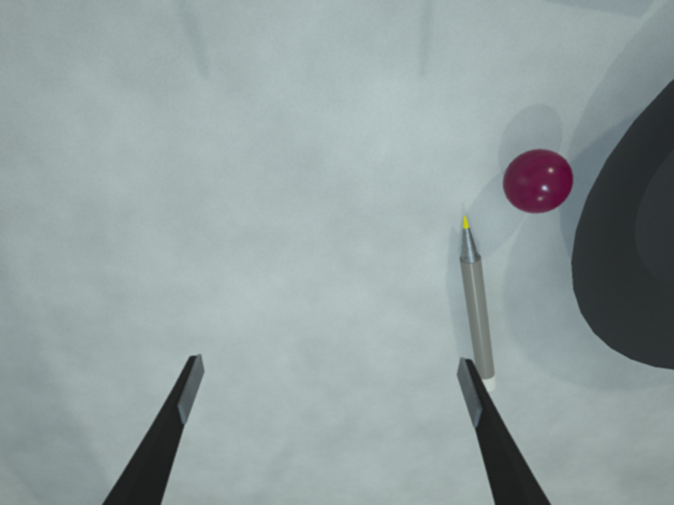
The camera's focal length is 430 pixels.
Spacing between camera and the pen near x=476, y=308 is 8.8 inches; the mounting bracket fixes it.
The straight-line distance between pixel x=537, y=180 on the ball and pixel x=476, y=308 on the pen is 3.1 inches.
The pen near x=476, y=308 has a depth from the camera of 8.8 inches.
